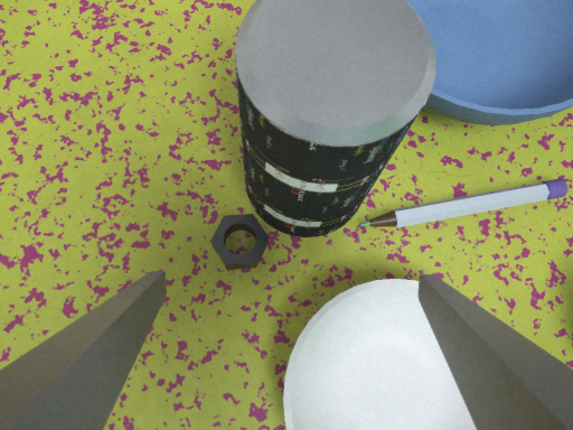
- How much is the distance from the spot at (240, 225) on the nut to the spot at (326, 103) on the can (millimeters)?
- 117 mm
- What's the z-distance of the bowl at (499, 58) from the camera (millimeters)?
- 297 mm
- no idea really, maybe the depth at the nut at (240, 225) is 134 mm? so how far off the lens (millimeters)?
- 252 mm
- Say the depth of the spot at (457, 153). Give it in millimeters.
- 281 mm
